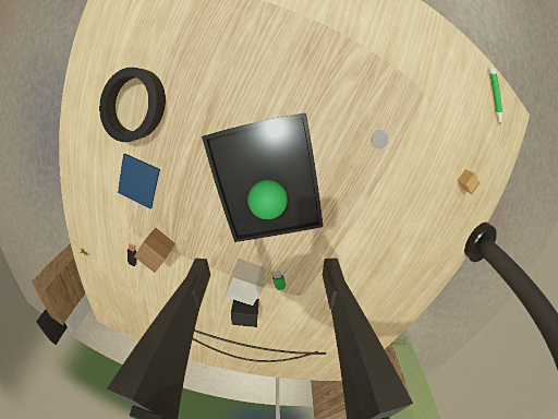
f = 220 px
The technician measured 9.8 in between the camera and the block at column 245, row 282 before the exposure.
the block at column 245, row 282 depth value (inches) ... 9.8
